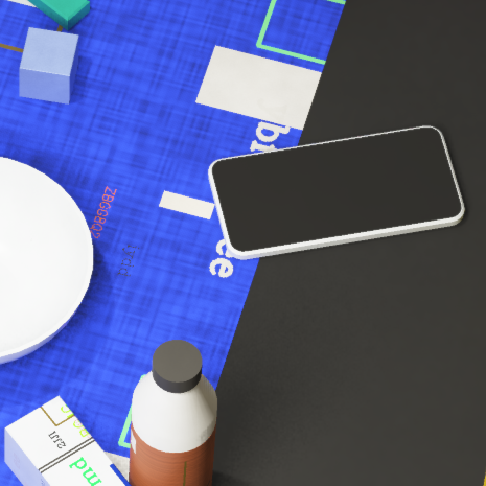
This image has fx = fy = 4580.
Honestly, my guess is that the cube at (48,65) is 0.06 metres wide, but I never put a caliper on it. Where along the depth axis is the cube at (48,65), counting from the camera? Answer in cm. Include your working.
Physical span ~ 3.7 cm
Edges: (21, 61), (76, 70)
Apparent span = sqrt((76 - 21)**2 + (70 - 61)**2) = 56 px
Depth = focal length * physical span / apparent span = 4580 * 3.7 / 56 = 302.6 cm
